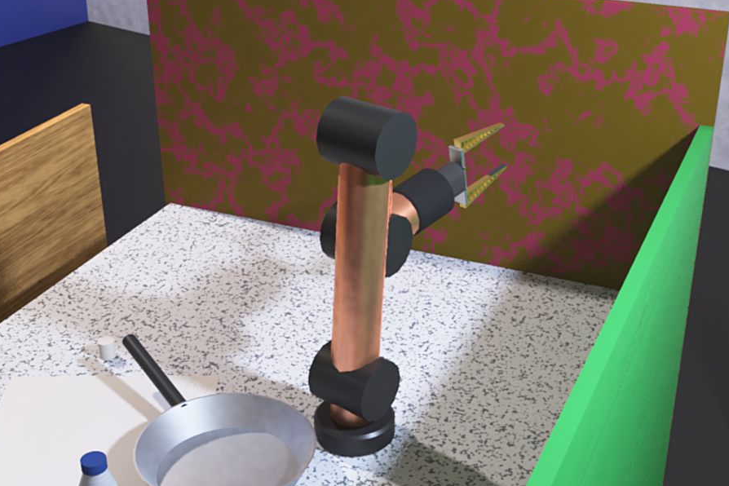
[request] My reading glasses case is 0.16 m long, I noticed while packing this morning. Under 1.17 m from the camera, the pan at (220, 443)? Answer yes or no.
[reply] No
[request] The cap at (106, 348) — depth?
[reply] I'd estimate 1.73 m.
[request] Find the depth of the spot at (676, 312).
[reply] Maybe 1.74 m.
